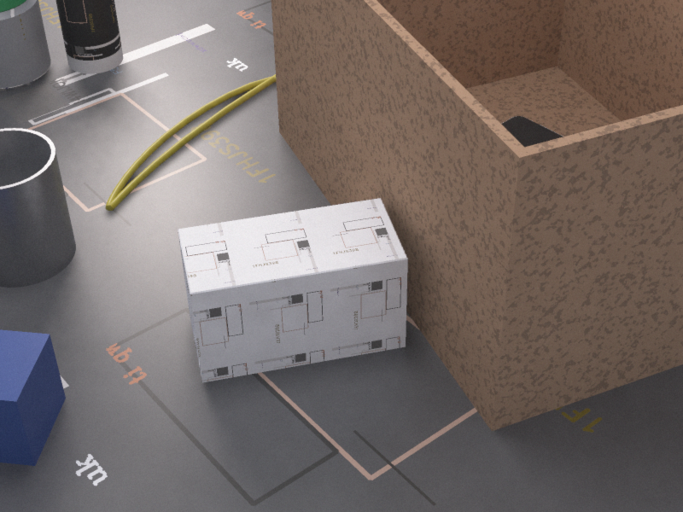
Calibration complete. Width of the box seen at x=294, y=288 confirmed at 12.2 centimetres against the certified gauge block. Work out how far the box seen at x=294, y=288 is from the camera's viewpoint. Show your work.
Physical size ≈ 12.2 cm, as given
Edges: (189, 306), (406, 272)
Apparent size = √((406 - 189)² + (306 - 272)²) = 220 px
Focal length ≈ 1110 px
Depth = focal length × physical size / apparent size = 1110 × 12.2 / 220 = 61.6 cm
